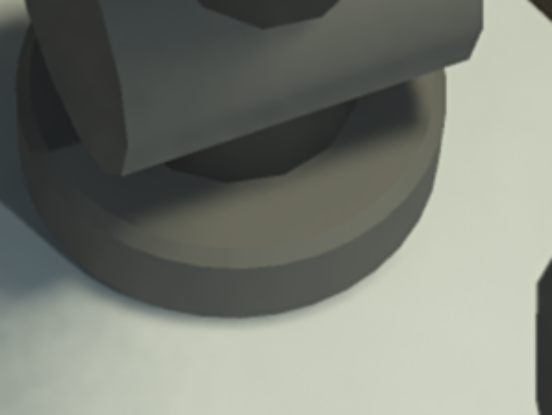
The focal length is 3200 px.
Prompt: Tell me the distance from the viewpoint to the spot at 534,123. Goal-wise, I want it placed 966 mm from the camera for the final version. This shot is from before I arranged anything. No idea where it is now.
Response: Estimated at 955 mm.

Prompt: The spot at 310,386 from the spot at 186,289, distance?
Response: My estimate is 45 mm.

